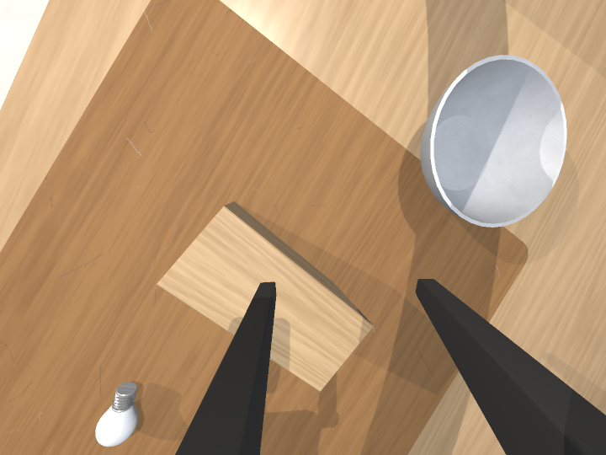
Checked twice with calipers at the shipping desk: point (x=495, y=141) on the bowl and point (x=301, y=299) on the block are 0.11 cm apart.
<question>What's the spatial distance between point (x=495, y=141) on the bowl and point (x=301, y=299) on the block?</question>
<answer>It looks closer to 23.8 cm, so I'd double-check that 0.11 cm.</answer>
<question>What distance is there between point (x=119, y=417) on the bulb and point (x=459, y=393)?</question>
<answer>32.8 cm</answer>
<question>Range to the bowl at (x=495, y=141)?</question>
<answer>23.2 cm</answer>
